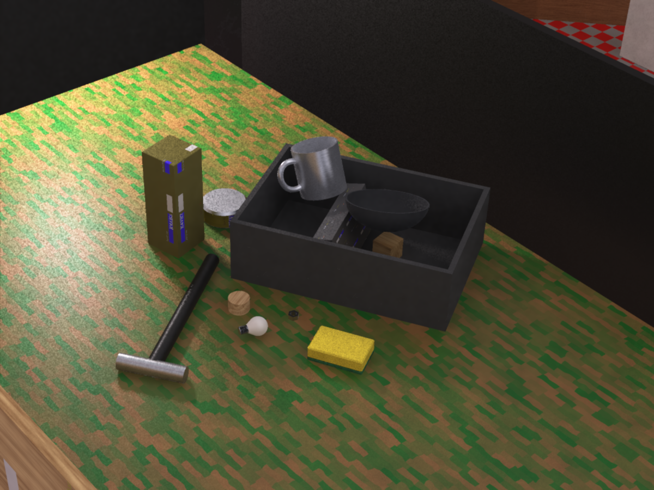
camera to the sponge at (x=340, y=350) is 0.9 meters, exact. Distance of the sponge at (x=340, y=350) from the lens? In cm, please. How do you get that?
Distance: about 90.0 cm (from the question)
Answer: 90.0 cm
